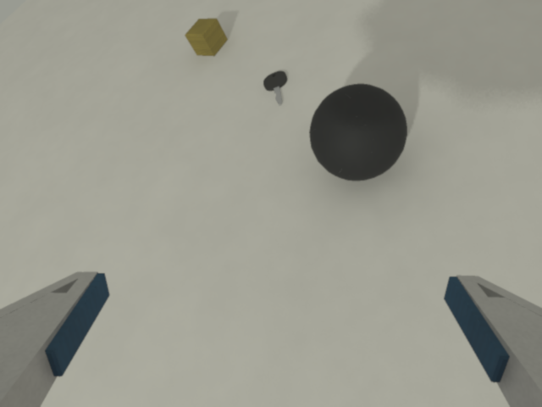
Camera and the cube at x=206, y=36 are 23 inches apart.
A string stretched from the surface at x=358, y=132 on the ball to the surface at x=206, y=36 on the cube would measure 14.8 inches.
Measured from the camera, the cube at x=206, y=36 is 23 inches away.
